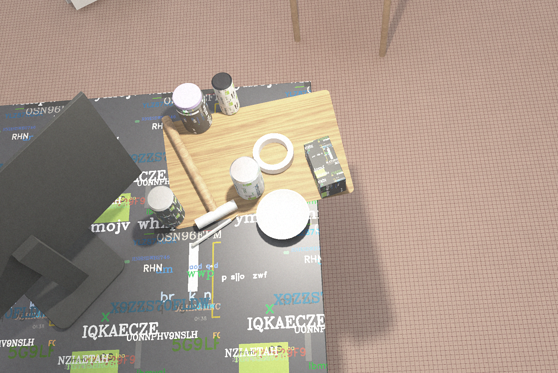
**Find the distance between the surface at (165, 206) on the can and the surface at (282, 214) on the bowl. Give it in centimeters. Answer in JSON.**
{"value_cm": 29.1}

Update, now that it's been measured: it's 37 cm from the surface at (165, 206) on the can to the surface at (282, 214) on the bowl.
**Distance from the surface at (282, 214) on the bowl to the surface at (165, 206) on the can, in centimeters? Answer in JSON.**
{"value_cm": 37}

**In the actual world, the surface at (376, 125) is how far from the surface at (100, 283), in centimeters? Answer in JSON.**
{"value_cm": 177.1}

